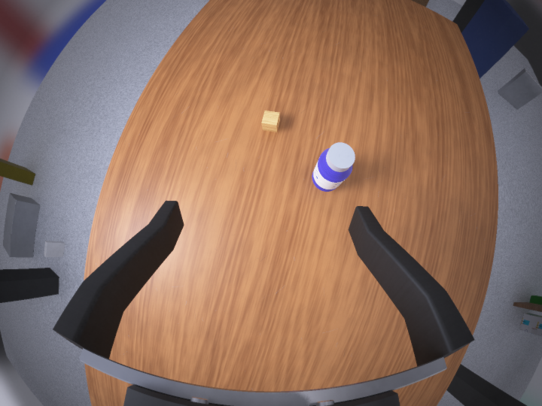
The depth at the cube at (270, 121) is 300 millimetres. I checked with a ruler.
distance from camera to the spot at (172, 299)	289 millimetres
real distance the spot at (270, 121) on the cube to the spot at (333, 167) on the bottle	131 millimetres
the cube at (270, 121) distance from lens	300 millimetres
